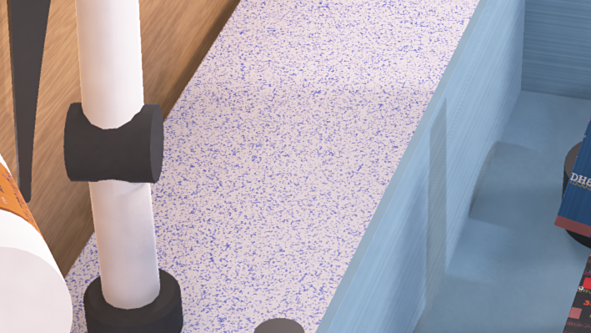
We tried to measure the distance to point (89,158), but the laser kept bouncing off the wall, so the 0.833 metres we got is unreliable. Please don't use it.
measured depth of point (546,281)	1.166 metres.
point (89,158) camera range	1.029 metres.
